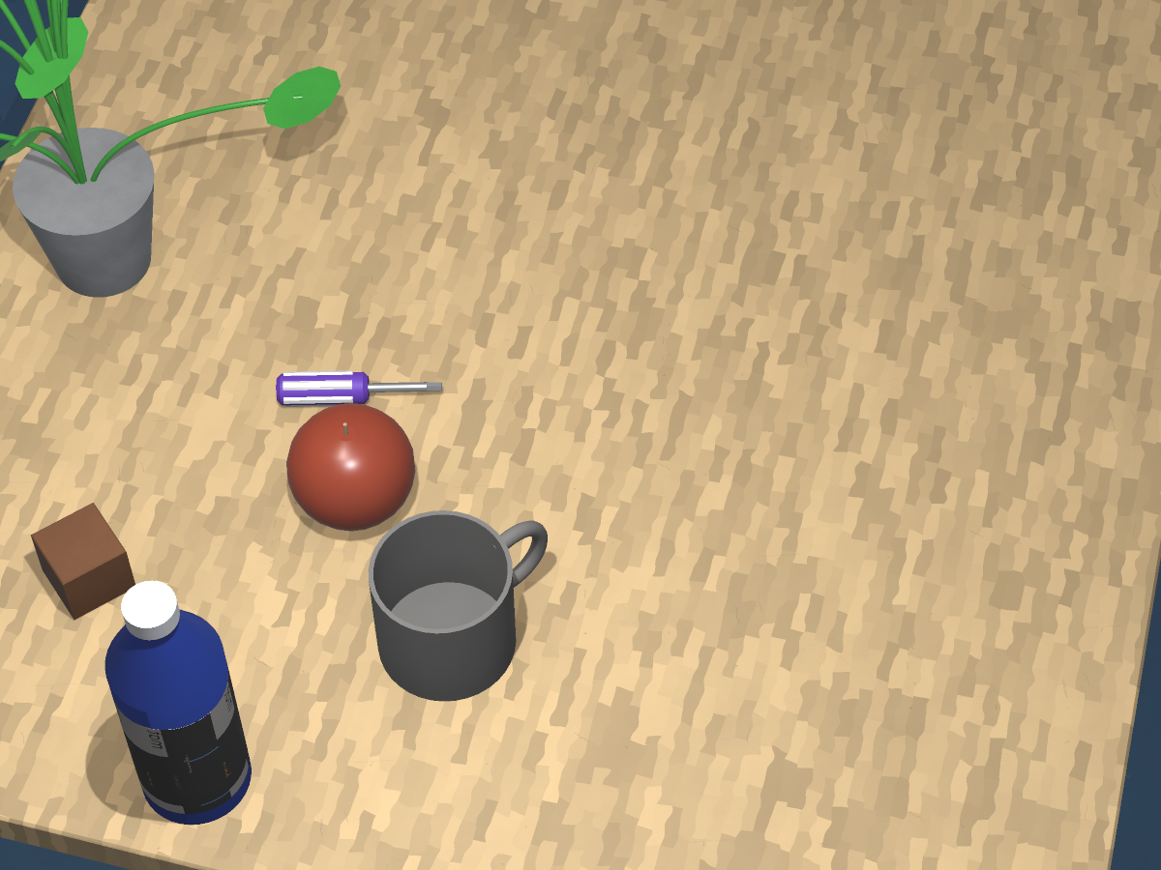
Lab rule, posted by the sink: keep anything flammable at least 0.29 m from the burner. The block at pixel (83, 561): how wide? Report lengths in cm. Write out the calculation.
Distance ≈ 159.2 cm
Edges: (48, 579), (119, 541)
Span in pixels = √((119 − 48)² + (579 − 541)²) = 81 px
Focal length ≈ 2550 px
Physical span = distance × span in pixels / focal length = 159.2 × 81 / 2550 = 5.1 cm
